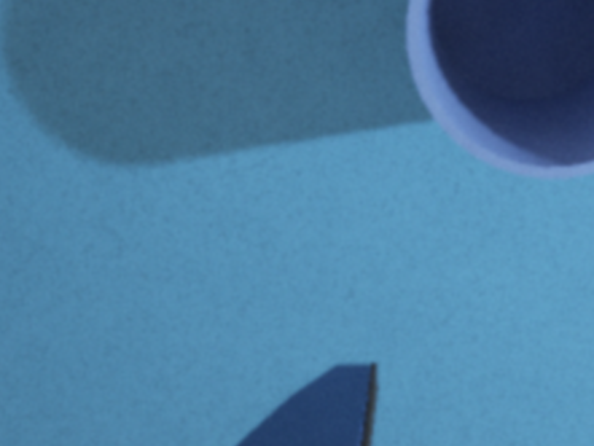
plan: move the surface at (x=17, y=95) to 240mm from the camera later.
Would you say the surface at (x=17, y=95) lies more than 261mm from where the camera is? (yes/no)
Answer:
Yes
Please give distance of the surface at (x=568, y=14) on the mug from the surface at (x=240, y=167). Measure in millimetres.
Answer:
139
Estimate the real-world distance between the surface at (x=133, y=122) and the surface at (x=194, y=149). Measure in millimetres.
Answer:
25
